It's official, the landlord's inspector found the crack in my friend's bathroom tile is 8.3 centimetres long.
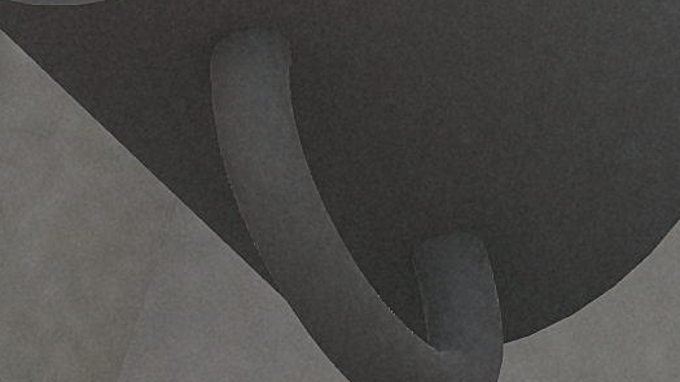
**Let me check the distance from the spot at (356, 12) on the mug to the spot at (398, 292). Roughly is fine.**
6 centimetres

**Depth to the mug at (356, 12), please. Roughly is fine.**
I'd estimate 63 centimetres.

